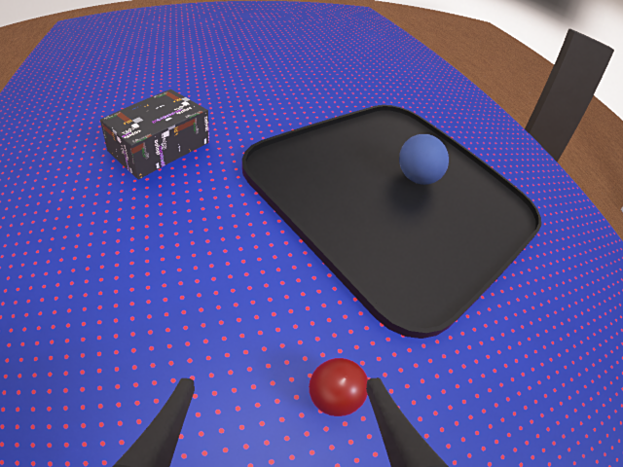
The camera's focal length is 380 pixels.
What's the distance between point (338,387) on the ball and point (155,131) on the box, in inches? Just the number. 11.7
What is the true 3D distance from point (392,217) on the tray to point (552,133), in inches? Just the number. 55
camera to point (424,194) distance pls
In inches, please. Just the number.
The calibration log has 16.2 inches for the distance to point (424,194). 16.2
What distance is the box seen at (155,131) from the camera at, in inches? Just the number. 13.8
